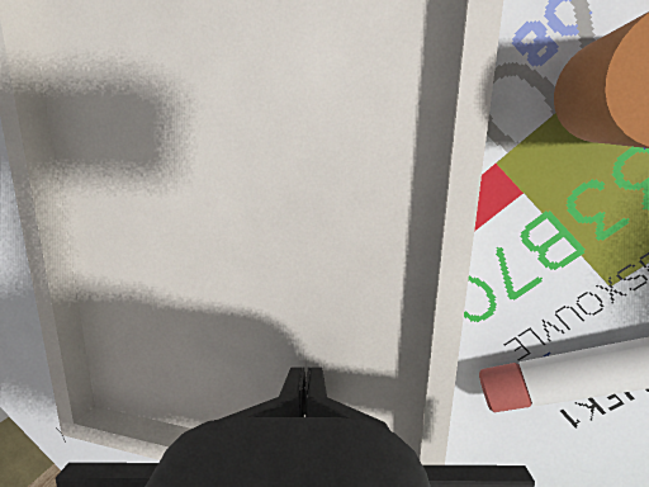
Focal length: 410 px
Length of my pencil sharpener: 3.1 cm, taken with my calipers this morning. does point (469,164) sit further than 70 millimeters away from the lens Yes
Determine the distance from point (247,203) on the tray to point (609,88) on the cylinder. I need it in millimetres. About 101 millimeters
